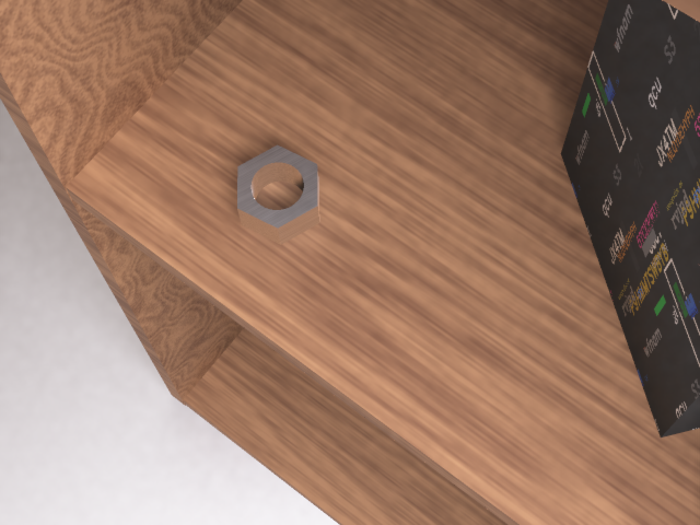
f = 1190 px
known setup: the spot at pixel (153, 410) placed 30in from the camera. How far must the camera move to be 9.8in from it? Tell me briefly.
Going by the figure you gave, it's 20.2in.
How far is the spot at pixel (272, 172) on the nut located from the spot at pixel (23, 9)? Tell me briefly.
Straight line: 4.7in.
